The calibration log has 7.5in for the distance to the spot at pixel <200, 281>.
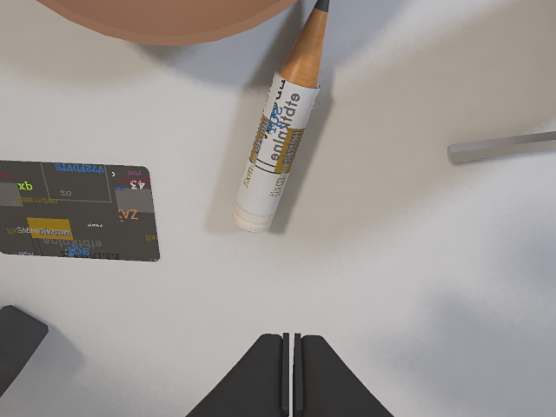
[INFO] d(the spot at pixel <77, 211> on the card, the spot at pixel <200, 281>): 2.2in
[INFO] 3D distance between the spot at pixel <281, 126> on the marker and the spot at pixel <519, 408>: 7.1in
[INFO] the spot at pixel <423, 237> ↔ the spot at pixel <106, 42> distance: 5.1in
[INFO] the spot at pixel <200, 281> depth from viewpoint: 7.5in
